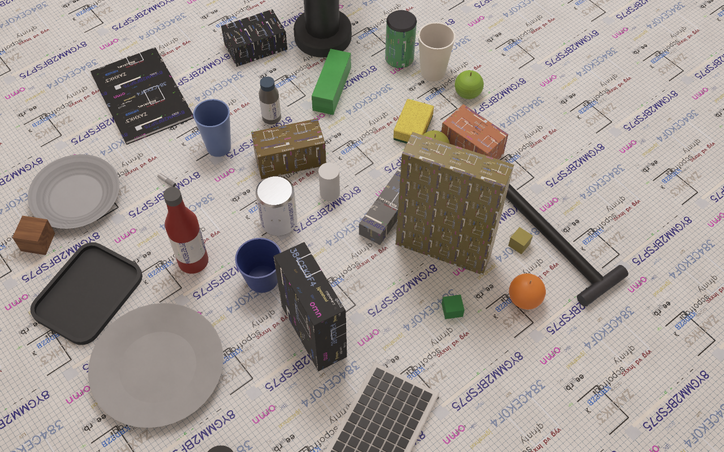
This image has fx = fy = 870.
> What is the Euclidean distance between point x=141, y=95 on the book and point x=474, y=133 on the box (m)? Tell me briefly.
Roughly 0.73 metres.
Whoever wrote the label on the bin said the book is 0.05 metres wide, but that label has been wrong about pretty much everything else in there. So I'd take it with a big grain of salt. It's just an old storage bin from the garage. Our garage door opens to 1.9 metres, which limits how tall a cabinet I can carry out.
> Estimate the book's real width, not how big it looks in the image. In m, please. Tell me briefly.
Looks like 0.16 metres.
